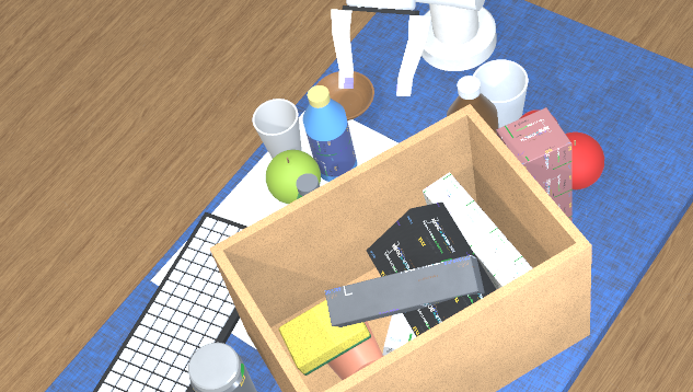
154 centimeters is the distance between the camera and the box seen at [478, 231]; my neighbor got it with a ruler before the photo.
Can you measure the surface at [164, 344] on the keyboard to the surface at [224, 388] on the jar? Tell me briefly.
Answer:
I get 20 centimeters.
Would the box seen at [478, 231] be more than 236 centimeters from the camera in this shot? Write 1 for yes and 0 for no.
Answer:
0
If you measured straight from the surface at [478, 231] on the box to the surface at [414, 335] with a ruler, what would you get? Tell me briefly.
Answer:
Straight line: 16 centimeters.
